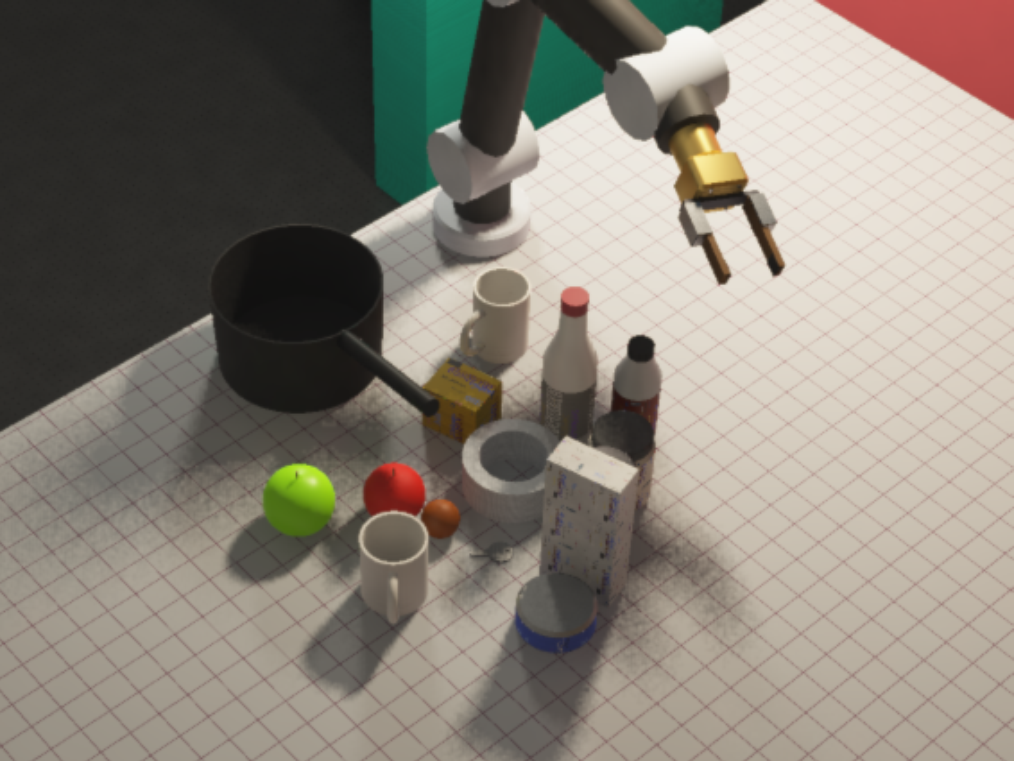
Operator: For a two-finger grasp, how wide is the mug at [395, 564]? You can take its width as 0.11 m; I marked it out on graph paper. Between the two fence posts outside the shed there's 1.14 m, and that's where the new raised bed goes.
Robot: 0.11 m
